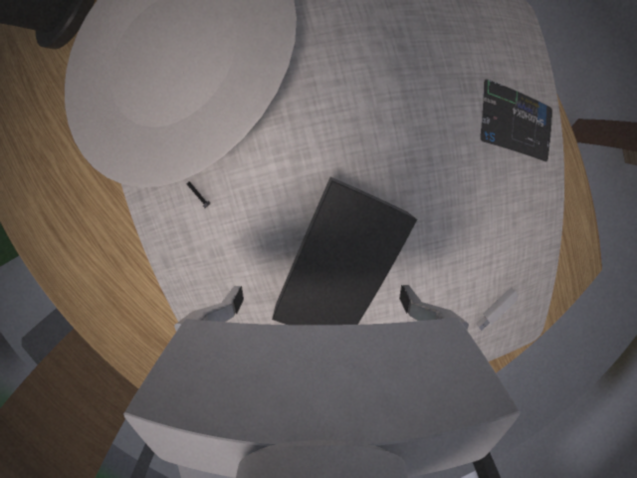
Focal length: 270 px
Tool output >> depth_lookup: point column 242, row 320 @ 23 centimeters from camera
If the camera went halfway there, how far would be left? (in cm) 11.5 centimeters.
